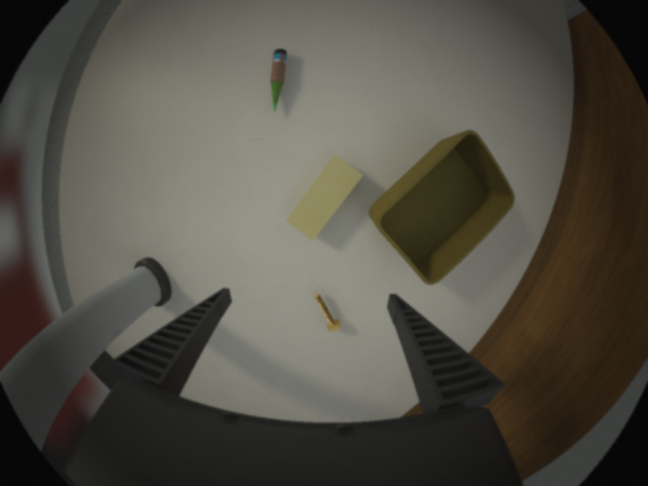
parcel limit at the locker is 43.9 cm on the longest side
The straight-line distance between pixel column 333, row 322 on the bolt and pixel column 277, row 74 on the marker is 31.3 cm.
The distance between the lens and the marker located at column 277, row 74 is 19.3 cm.
